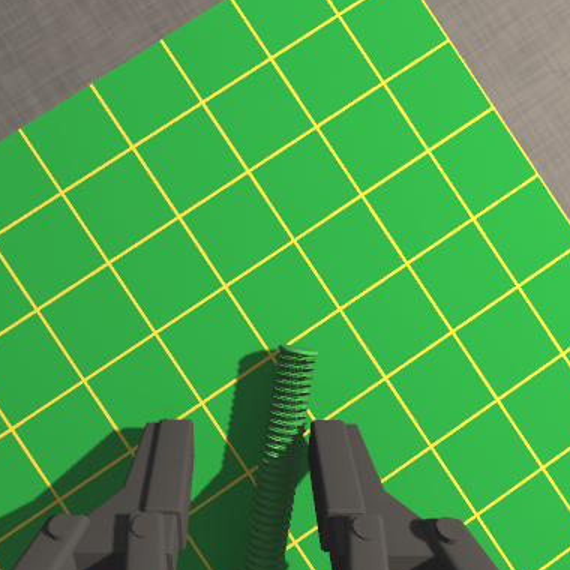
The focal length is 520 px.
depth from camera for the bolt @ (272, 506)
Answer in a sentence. It's 0.122 metres away.
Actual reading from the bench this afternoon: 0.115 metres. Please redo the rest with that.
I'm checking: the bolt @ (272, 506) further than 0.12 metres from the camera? No
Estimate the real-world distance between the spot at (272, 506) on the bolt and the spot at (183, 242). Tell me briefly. 0.062 metres
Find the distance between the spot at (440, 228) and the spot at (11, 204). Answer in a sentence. I get 0.103 metres.
